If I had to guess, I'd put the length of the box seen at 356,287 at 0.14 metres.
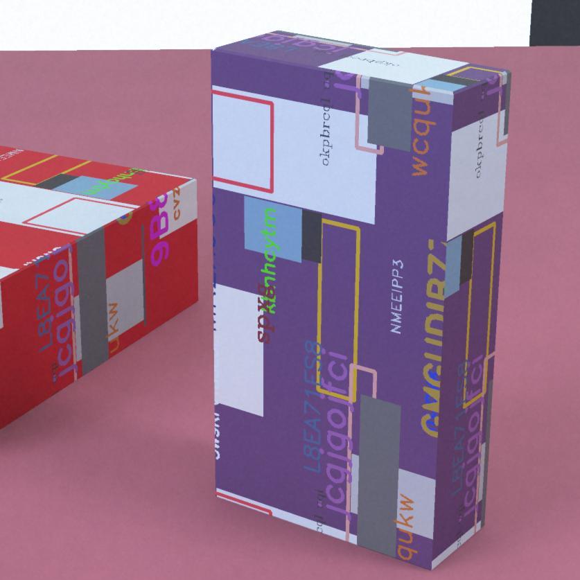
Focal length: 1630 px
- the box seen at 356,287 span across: 0.1 metres
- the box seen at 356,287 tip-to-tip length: 0.17 metres
